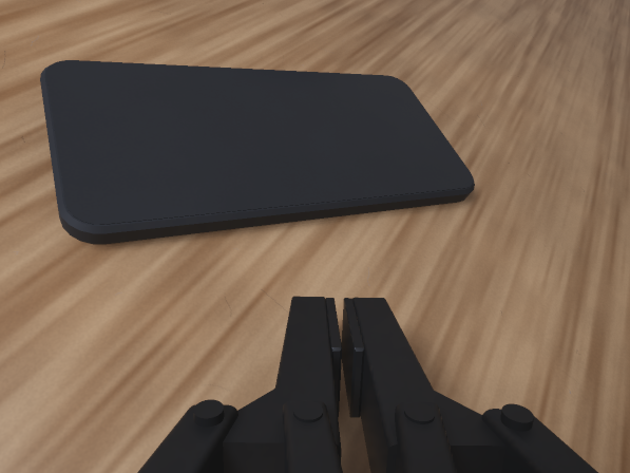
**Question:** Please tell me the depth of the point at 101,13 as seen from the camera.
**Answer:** 19.6 centimeters

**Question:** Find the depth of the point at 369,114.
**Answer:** 20.1 centimeters

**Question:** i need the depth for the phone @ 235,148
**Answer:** 16.1 centimeters

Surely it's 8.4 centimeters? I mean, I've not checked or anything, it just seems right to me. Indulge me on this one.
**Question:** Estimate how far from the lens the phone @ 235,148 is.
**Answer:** 16.1 centimeters

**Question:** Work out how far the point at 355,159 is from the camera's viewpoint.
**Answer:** 17.9 centimeters

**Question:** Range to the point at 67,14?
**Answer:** 18.8 centimeters

